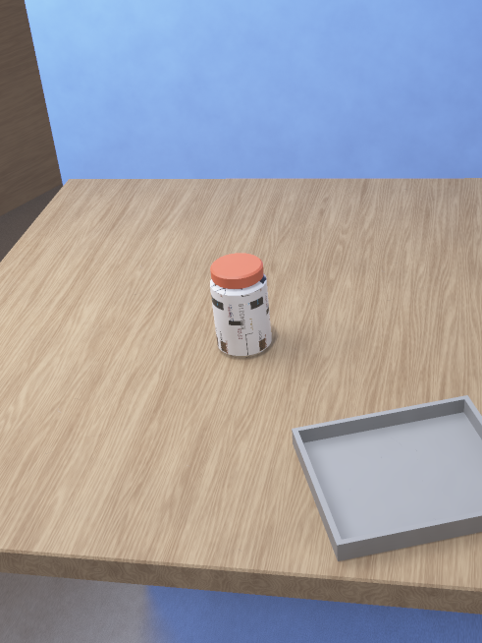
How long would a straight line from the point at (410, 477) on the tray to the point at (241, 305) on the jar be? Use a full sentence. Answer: The 3D distance between the point at (410, 477) on the tray and the point at (241, 305) on the jar comes to 10.6 inches.
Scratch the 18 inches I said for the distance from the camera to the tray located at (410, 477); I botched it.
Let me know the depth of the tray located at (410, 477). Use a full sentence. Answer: The range from the camera to the tray located at (410, 477) is 34.4 inches.
